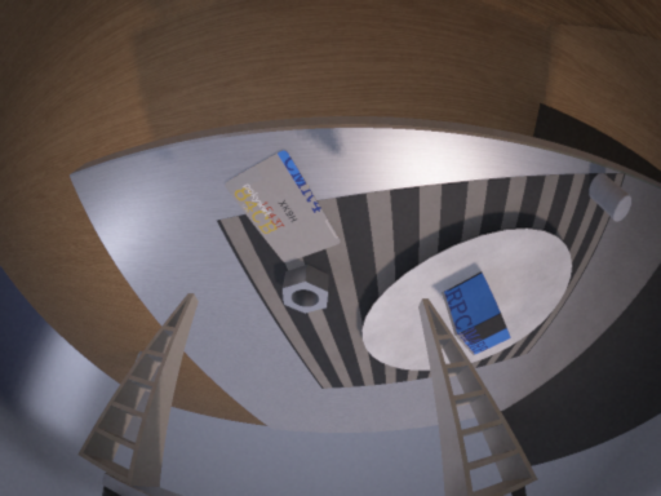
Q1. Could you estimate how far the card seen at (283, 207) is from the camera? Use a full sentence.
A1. Measured from the camera, the card seen at (283, 207) is 19 centimeters away.

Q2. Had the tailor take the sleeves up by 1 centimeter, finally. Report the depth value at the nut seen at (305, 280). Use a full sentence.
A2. The z-distance from the camera to the nut seen at (305, 280) is 21 centimeters.

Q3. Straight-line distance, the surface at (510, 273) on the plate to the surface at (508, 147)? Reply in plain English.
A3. Straight-line distance, the surface at (510, 273) on the plate to the surface at (508, 147): 14 centimeters.

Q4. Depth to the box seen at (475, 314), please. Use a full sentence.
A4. The z-distance from the camera to the box seen at (475, 314) is 20 centimeters.

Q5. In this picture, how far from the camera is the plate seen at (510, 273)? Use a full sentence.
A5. The plate seen at (510, 273) has a depth from the camera of 22 centimeters.

